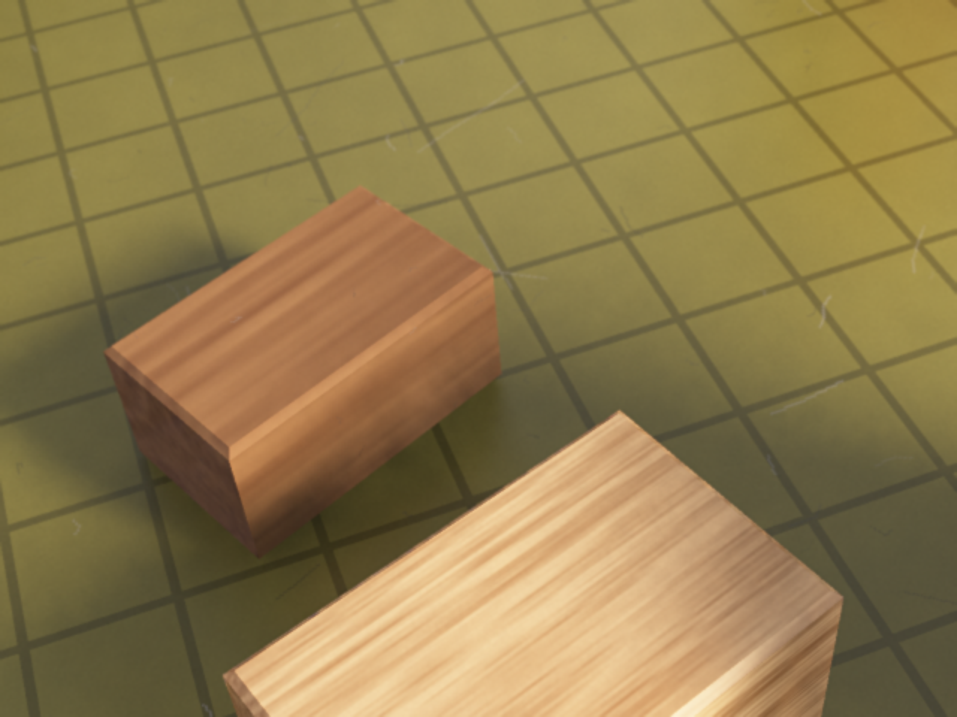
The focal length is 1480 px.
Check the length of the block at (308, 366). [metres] 0.066m.
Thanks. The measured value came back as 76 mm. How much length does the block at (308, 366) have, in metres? 0.076m.
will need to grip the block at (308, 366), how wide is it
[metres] 0.051m.
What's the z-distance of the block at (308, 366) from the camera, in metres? 0.284m.
